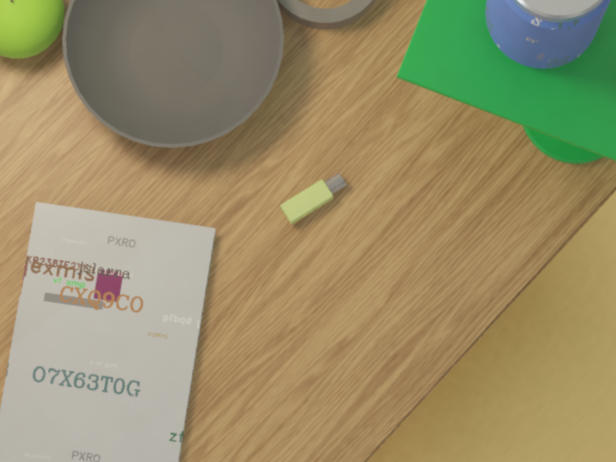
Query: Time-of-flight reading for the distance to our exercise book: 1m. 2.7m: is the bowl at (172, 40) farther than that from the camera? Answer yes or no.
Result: no
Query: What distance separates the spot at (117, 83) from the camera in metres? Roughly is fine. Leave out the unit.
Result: 2.1
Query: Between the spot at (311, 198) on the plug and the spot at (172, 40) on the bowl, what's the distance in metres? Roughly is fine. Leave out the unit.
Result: 0.2
